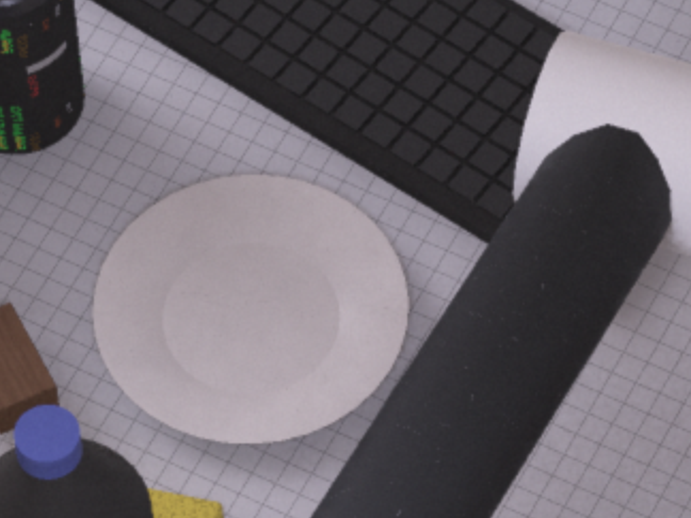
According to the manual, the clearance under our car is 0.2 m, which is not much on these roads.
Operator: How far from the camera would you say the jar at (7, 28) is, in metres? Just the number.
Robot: 2.8
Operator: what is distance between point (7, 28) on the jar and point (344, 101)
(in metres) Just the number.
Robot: 0.2
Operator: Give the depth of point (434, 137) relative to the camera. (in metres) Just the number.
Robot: 2.9
